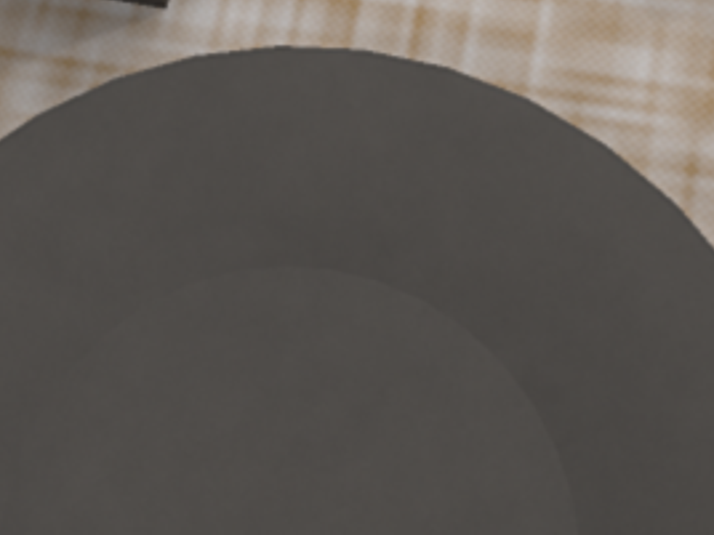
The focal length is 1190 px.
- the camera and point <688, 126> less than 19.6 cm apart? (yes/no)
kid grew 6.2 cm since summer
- no
